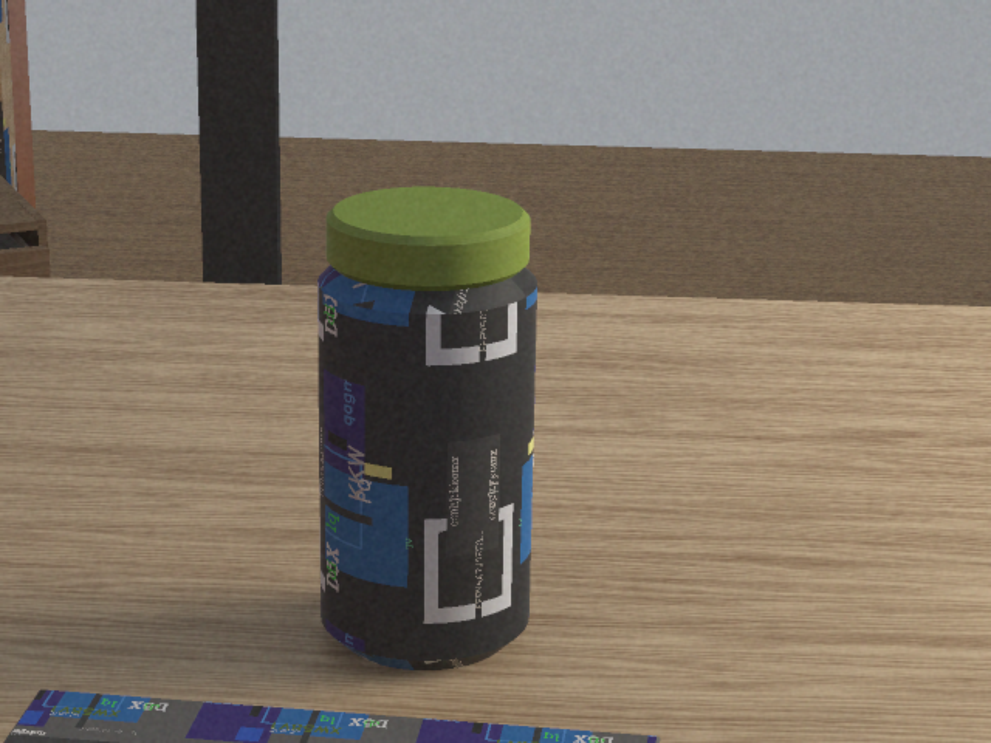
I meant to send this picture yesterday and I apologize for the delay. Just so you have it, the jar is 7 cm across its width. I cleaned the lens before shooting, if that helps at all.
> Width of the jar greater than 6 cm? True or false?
True.
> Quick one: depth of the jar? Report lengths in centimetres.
71 cm.
